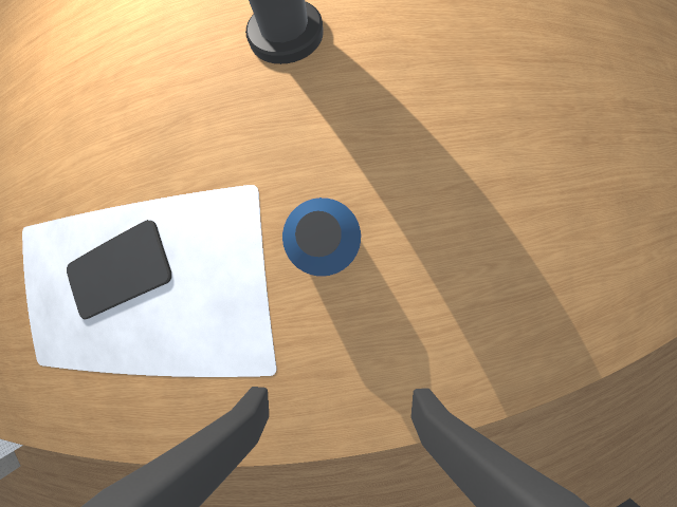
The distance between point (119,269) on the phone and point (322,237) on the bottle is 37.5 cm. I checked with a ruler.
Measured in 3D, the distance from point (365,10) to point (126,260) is 57.3 cm.
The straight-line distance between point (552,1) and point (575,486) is 277.1 cm.
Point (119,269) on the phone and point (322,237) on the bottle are 37.5 cm apart.
